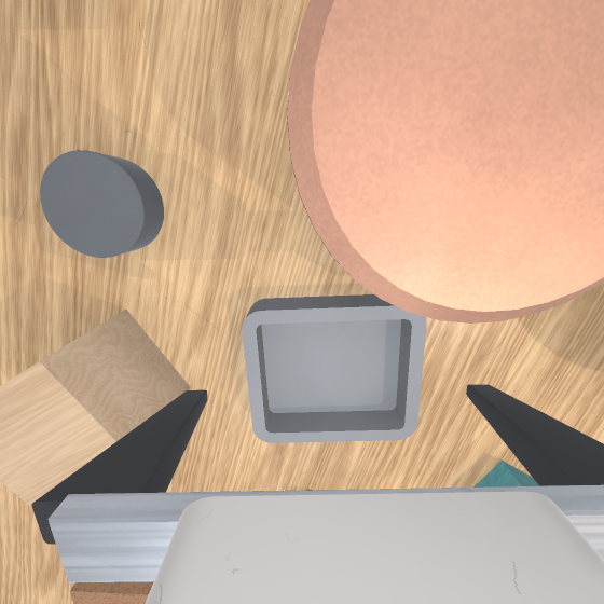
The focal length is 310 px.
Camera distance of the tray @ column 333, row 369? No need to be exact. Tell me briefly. About 0.18 m.
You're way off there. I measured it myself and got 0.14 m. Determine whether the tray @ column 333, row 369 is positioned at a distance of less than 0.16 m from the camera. yep
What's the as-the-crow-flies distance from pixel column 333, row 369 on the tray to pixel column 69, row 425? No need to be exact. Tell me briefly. Straight line: 0.1 m.
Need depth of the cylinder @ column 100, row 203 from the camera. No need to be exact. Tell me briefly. It's 0.11 m away.
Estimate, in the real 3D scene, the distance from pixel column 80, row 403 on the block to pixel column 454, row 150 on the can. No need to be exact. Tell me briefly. 0.12 m
